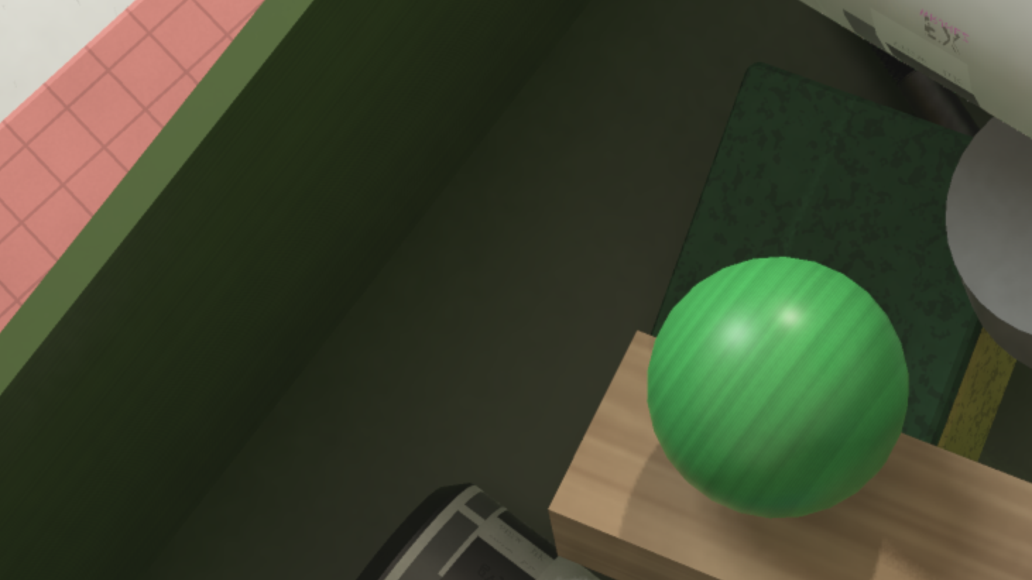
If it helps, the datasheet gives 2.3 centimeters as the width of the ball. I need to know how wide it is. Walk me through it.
Actual size ≈ 2.3 cm, as given
No estimate is needed, so the answer is 2.3 cm.
